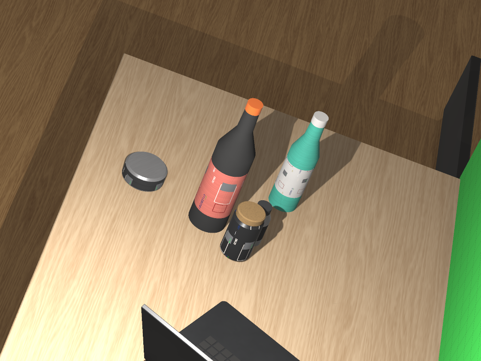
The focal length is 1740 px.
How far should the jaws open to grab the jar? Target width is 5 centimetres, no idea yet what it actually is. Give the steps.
Distance from the camera ≈ 327.7 cm
Edge pixels: (228, 224), (257, 237)
Apparent size = sqrt((257 - 228)^2 + (237 - 224)^2) = 32 px
Real size = distance from the camera * apparent size / focal length = 327.7 * 32 / 1740 = 6.0 cm
